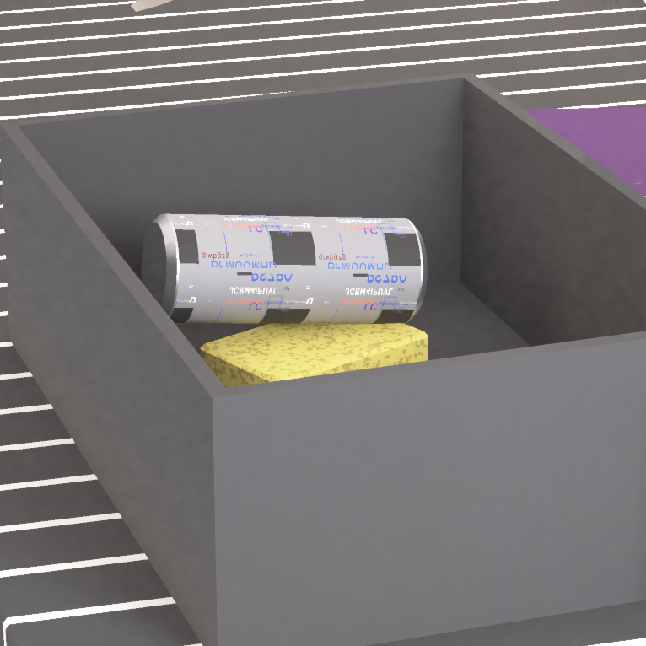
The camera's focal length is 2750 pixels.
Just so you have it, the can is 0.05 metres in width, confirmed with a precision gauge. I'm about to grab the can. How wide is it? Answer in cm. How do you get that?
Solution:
Real size = 5.0 cm (from the question)
There's nothing to calculate: the width is 5.0 cm.
